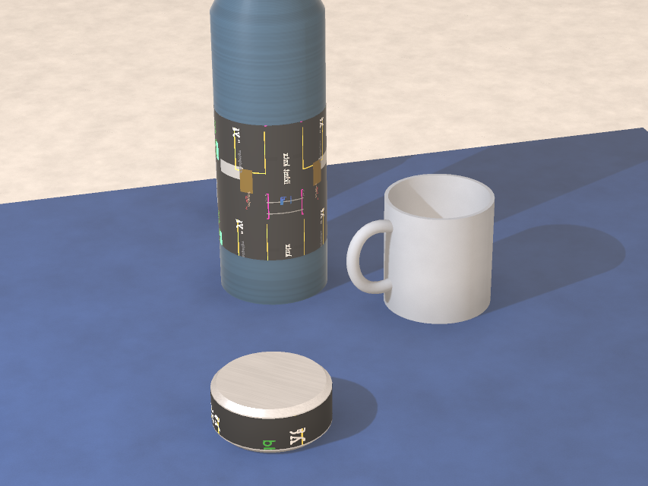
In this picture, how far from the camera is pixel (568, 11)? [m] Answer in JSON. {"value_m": 3.956}
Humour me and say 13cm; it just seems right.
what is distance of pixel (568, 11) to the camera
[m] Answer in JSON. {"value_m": 3.956}
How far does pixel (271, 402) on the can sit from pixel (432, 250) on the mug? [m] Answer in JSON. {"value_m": 0.208}
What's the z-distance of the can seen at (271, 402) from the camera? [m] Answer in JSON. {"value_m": 1.092}
